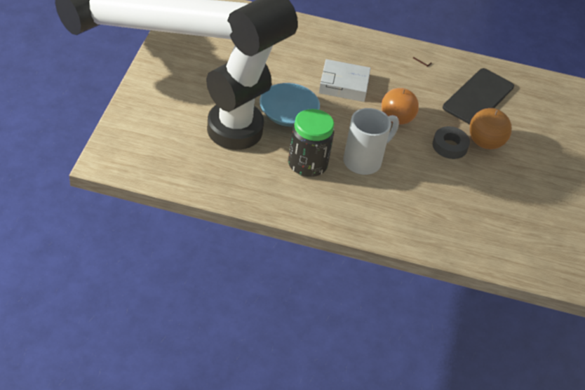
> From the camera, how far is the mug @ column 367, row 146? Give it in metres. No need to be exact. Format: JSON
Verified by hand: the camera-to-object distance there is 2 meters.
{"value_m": 2}
